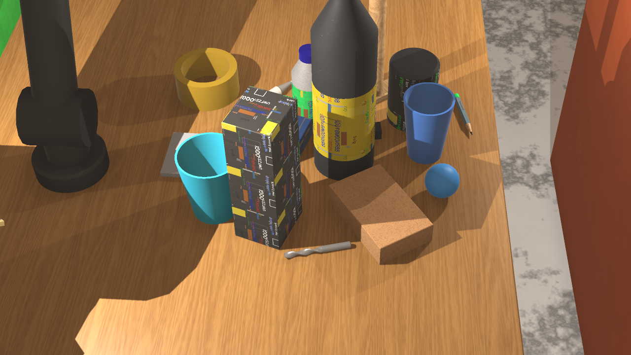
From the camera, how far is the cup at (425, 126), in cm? 127.5 centimeters
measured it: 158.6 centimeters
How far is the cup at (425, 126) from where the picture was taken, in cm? 158.6 centimeters
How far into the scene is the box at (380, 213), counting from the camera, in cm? 152.6 centimeters
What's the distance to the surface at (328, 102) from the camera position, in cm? 151.8 centimeters
